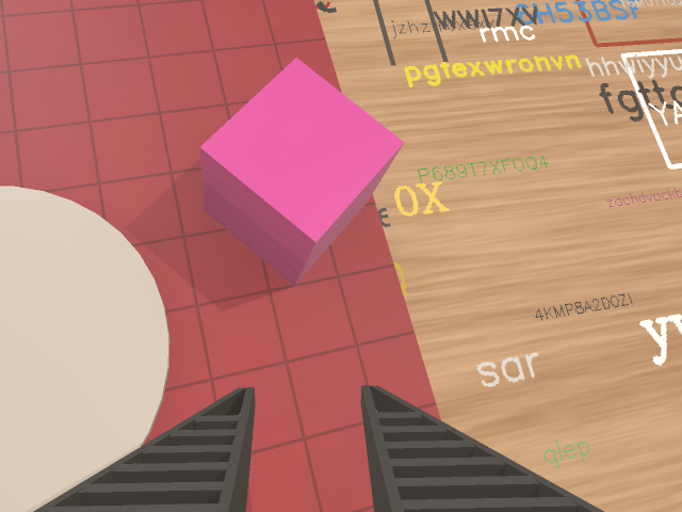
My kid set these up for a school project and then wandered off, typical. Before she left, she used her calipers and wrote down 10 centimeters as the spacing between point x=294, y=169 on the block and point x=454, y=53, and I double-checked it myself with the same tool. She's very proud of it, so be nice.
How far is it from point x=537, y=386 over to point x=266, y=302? 8.2 centimeters
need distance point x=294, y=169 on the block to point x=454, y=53 10 centimeters
